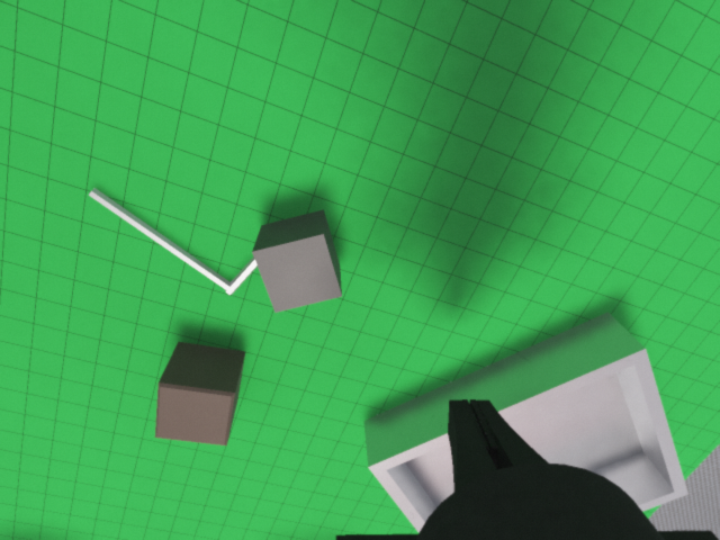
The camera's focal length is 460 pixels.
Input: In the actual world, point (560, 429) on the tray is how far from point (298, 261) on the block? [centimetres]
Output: 18.3 cm
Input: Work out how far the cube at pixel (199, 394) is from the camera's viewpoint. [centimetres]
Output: 19.4 cm
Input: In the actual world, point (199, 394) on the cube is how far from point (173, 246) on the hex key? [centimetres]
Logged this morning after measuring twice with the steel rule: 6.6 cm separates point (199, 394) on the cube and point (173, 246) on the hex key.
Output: 6.6 cm
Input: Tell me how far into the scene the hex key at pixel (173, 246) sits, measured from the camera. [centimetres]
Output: 20.4 cm
